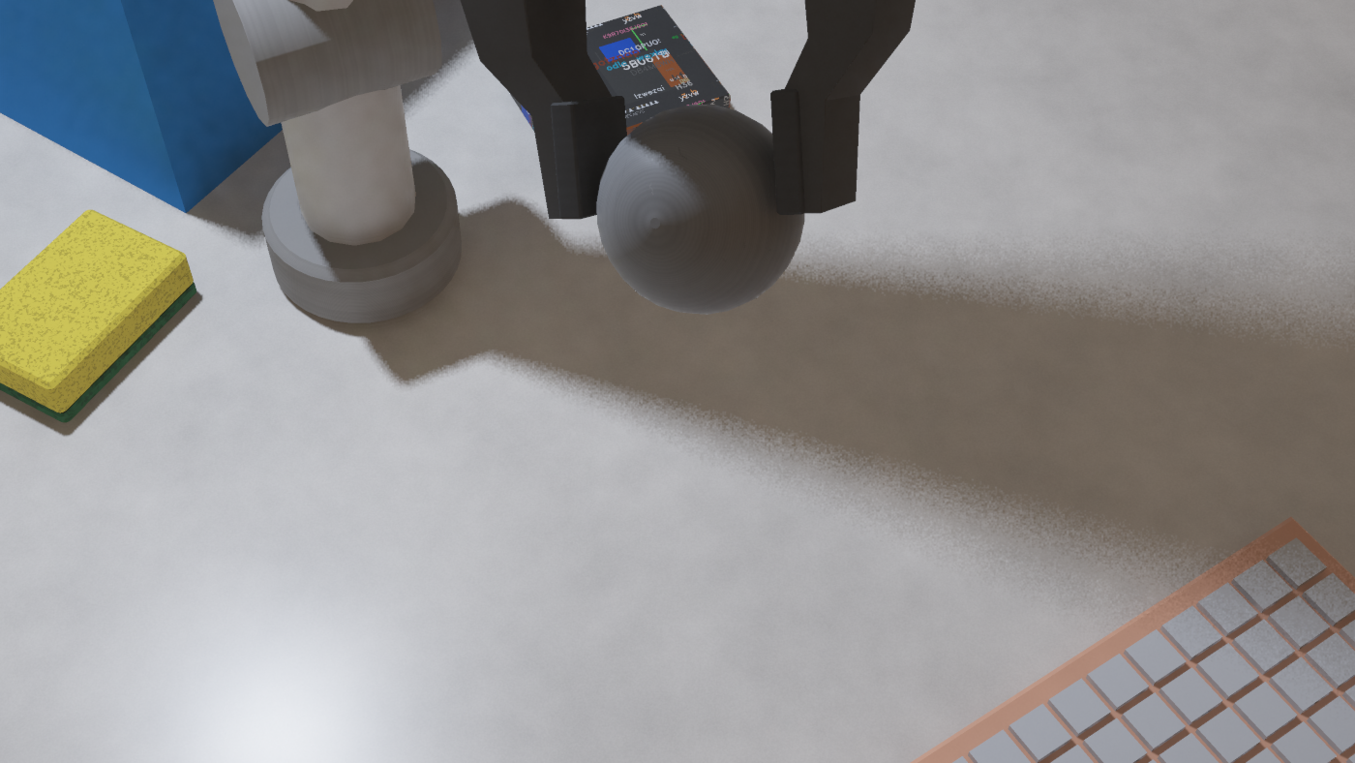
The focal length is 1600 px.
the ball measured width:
37 mm
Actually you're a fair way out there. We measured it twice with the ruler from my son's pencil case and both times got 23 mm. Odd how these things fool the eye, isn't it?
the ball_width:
23 mm
